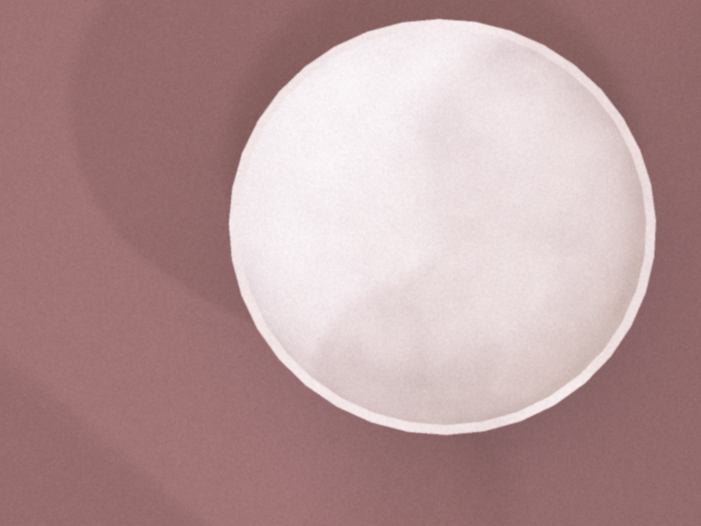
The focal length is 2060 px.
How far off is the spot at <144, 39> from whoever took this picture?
Around 71 cm.
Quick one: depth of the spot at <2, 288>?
70 cm, roughly.
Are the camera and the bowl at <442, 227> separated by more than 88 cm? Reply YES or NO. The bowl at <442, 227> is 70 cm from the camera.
NO
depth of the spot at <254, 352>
The depth is 69 cm.
